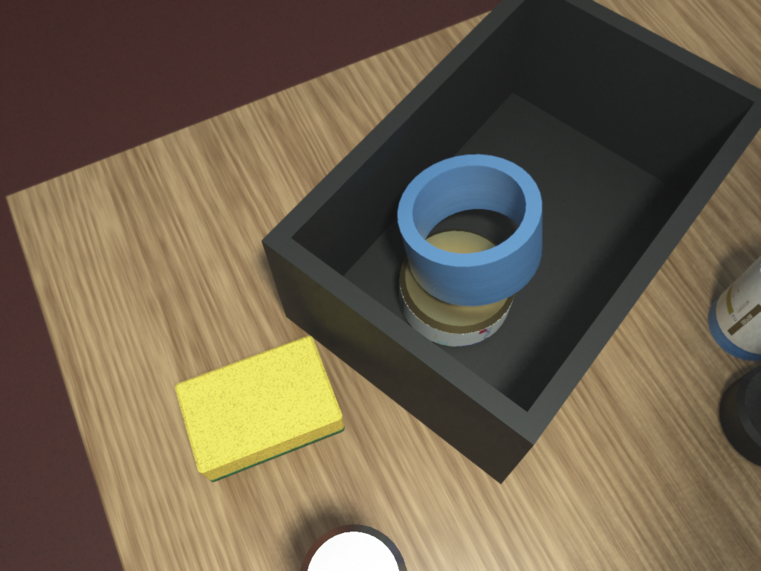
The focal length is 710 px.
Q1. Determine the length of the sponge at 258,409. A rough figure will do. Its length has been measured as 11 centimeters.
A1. 11 centimeters.

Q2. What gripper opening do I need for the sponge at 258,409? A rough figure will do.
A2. Approximately 8 centimeters.

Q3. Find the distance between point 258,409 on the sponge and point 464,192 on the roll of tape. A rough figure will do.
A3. Approximately 24 centimeters.

